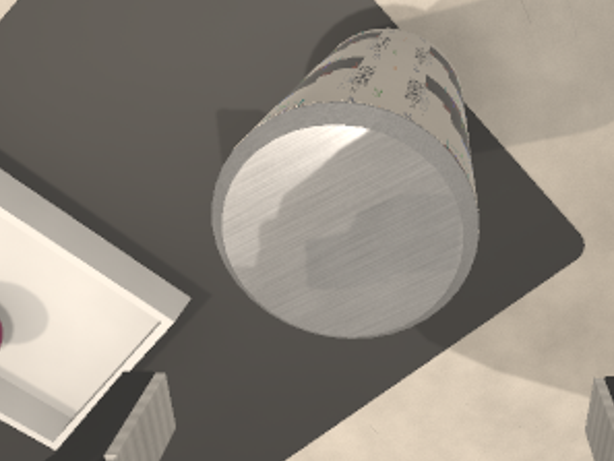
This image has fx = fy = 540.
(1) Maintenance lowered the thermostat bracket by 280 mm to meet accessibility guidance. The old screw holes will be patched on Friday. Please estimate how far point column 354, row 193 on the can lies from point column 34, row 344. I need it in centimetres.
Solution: 27.5 cm.
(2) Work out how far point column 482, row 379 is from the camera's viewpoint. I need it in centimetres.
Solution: 30.2 cm.
